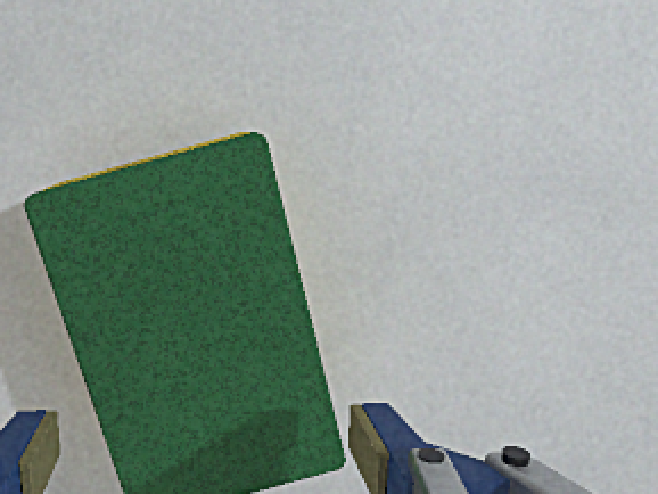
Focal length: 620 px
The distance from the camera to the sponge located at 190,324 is 5.8in.
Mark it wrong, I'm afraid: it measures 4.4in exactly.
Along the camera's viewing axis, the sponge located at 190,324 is 4.4in out.
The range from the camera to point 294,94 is 5.3in.
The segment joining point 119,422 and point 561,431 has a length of 4.4in.
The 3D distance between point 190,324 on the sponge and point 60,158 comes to 1.9in.
